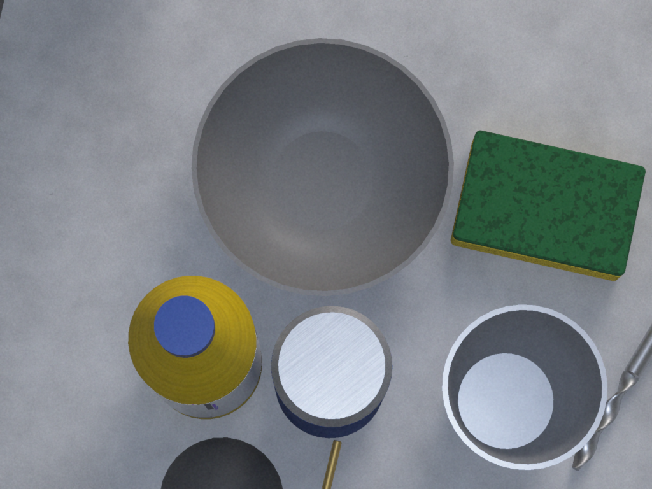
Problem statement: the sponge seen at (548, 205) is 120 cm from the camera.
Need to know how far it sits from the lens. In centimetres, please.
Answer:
Depth: 120 cm.
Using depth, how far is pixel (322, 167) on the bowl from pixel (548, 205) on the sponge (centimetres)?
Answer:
Straight line: 14.4 cm.
